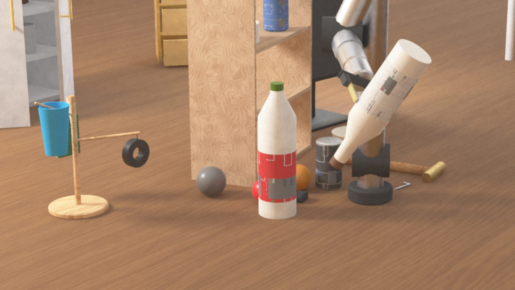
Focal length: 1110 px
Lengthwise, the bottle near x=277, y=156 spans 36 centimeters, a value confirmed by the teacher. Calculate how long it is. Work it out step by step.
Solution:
Physical span ≈ 36.0 cm (from the question)
Answer: 36.0 cm
